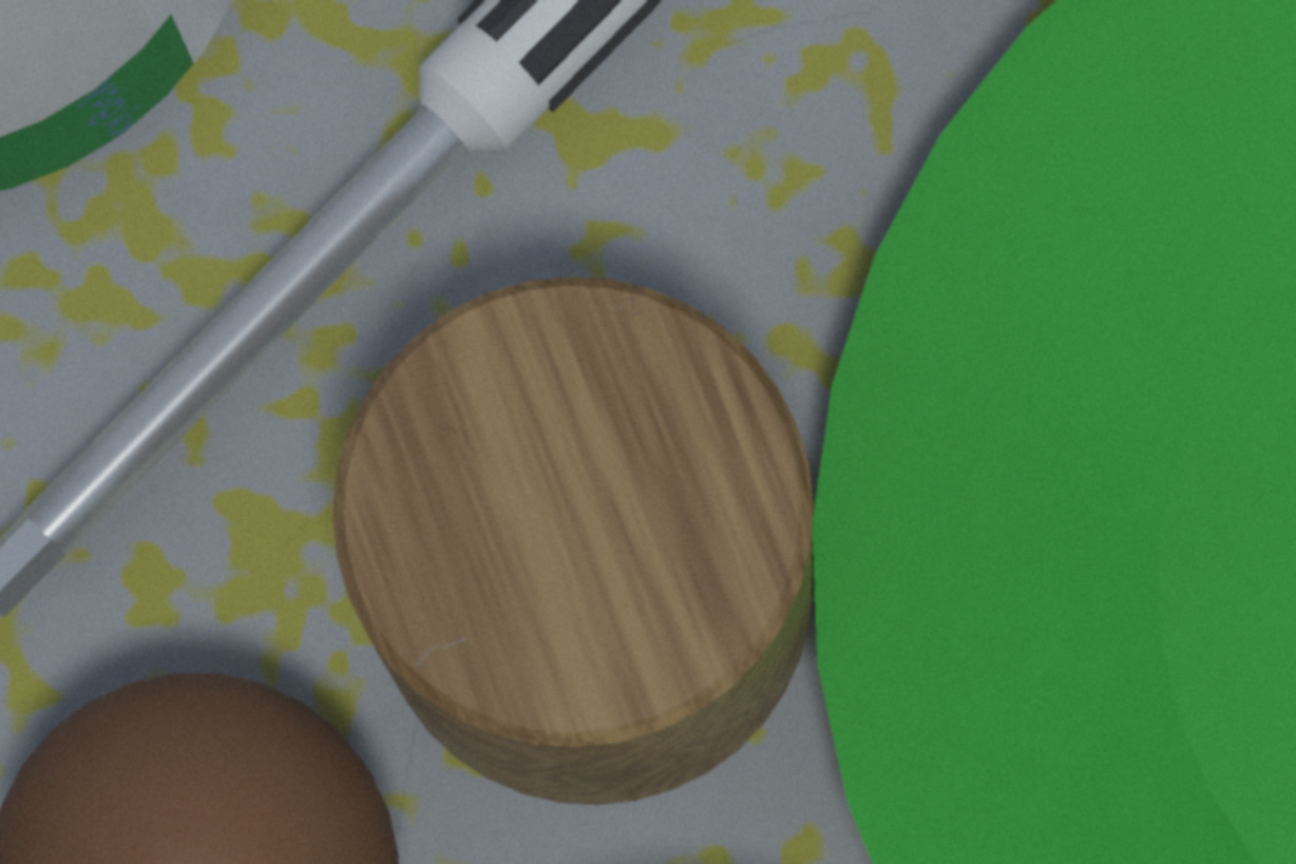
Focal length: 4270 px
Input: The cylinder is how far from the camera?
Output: I'd say 430 millimetres.
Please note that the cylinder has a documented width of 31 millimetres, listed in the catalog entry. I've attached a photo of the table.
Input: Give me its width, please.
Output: Using the given value, 31 millimetres.
